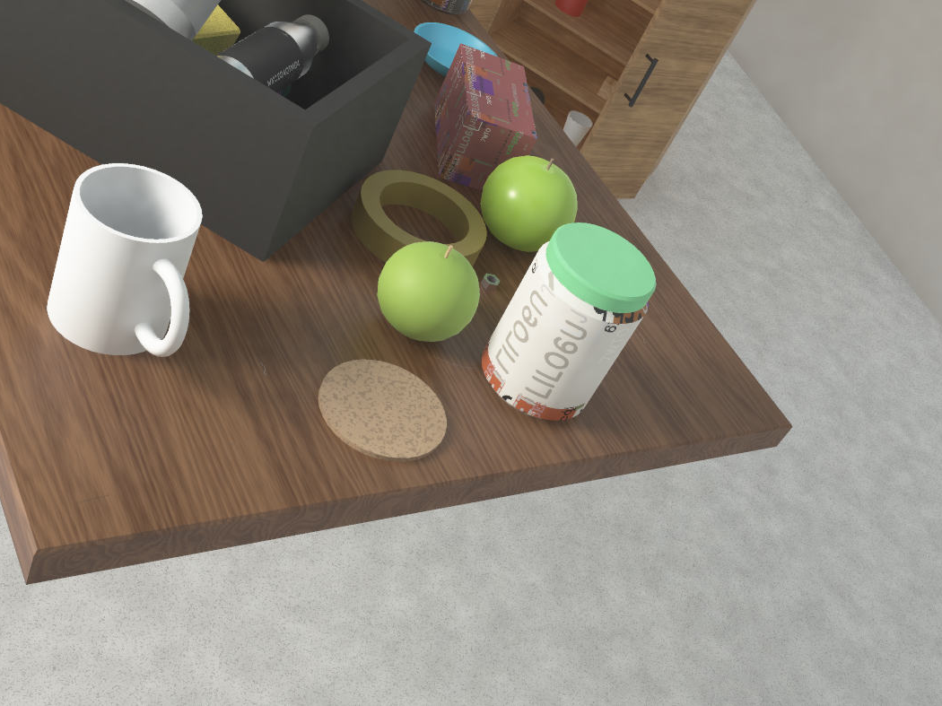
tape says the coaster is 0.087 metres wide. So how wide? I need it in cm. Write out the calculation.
Physical size ≈ 8.7 cm, as given
So the width is 8.7 cm.
